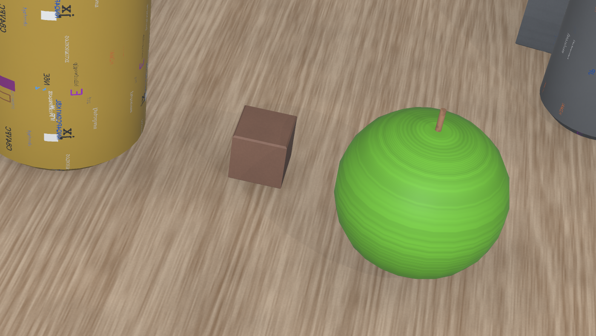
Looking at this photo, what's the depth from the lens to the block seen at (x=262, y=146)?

493 millimeters

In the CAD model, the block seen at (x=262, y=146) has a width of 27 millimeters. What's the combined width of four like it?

108 millimeters

